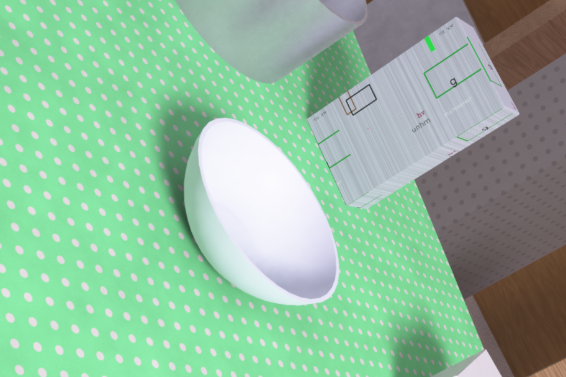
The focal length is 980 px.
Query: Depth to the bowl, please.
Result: The bowl sits about 699 mm away.
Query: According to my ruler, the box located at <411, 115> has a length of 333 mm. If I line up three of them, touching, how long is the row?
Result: Going by the figure you gave, it's 999 mm.
